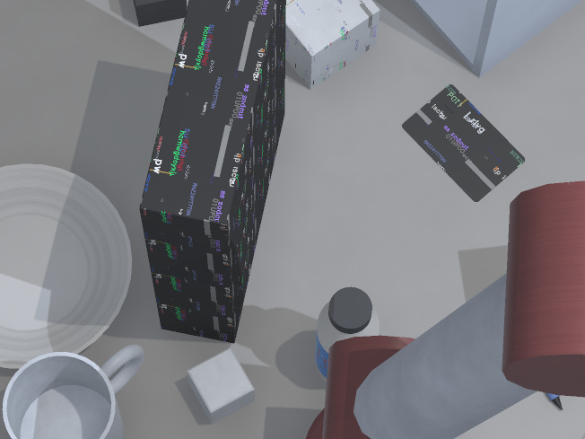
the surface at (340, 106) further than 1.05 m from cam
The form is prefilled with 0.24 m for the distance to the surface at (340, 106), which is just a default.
Yep.
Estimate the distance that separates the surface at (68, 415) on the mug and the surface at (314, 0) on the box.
0.36 m.
